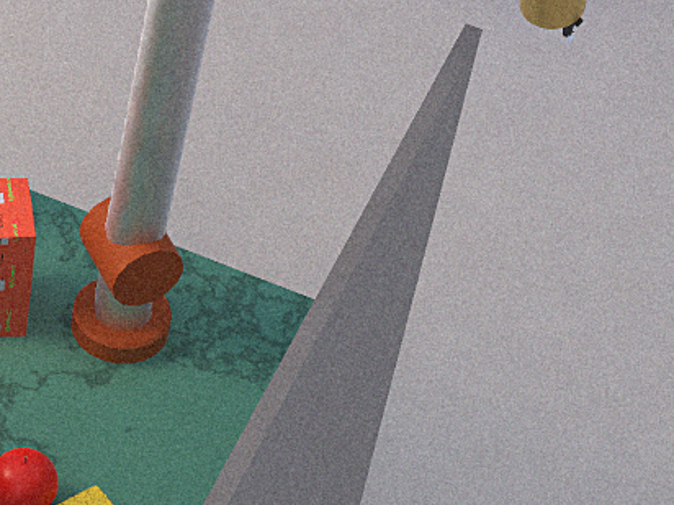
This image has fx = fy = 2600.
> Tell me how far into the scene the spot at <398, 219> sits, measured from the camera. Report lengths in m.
2.79 meters
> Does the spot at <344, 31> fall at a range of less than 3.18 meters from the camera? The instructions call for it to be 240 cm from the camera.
Nope
